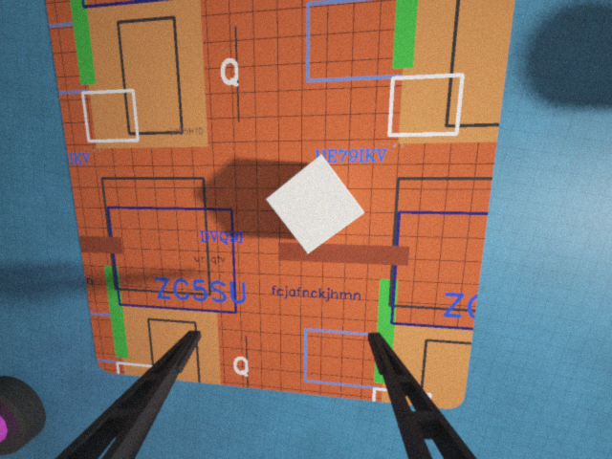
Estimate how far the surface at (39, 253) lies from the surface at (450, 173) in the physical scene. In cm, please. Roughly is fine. Roughly 42 cm.
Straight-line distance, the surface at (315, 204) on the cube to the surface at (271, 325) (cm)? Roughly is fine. Roughly 14 cm.
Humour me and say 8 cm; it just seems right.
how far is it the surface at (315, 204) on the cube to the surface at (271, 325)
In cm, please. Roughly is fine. Roughly 14 cm.
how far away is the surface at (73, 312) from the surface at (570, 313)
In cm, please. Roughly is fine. Roughly 49 cm.
